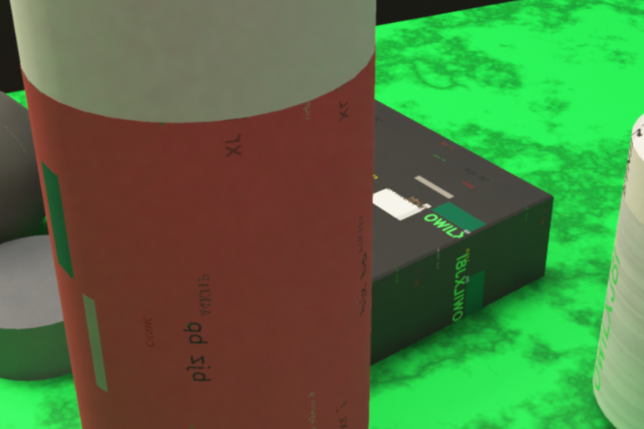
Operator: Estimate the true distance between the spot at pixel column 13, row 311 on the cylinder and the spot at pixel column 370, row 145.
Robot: around 6.9 in
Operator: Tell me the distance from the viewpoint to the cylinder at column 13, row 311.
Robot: around 14.7 in
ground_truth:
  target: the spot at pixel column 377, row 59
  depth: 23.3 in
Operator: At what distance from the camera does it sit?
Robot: 23.3 in
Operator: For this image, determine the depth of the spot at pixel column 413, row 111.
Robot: around 21.3 in
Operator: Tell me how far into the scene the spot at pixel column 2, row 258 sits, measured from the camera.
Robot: around 15.7 in
